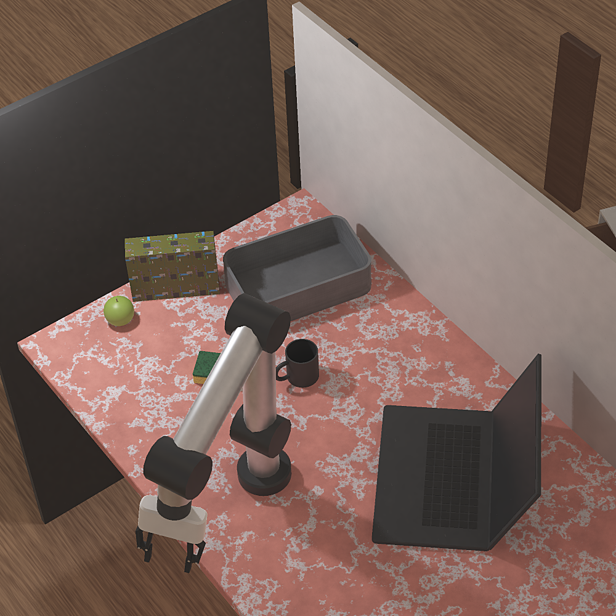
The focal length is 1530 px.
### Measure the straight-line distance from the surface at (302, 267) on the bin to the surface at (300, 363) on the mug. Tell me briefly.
I get 0.37 m.

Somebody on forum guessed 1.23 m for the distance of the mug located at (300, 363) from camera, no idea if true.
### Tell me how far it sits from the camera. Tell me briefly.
Estimated at 3.34 m.

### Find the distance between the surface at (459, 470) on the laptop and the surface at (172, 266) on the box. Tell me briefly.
I'd say 0.82 m.

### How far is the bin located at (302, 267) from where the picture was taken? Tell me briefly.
It's roughly 3.64 m from the lens.

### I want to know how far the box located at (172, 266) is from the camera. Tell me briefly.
Its depth is about 3.51 m.

